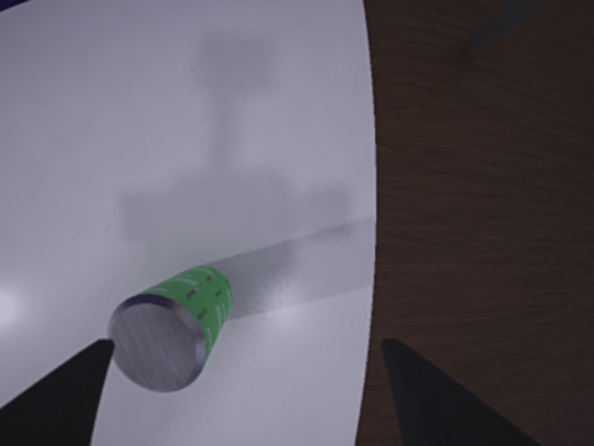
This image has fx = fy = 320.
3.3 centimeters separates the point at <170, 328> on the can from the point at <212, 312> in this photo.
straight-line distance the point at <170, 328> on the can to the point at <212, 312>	3.3 centimeters
